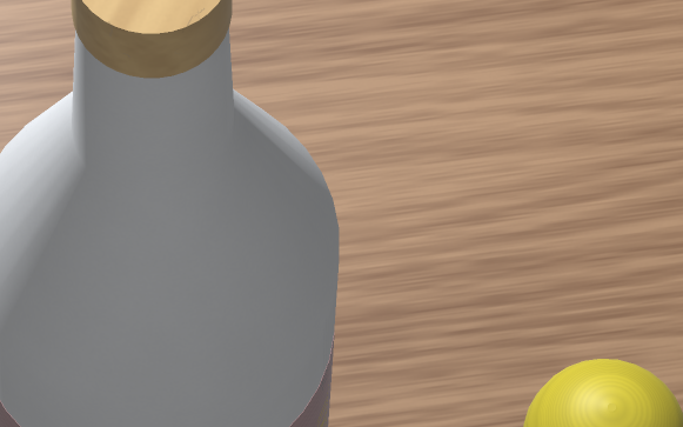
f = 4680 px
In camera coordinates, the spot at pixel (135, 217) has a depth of 90.9 centimetres.
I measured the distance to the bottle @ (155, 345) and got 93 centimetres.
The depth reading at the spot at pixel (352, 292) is 116.1 centimetres.
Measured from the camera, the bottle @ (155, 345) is 93 centimetres away.
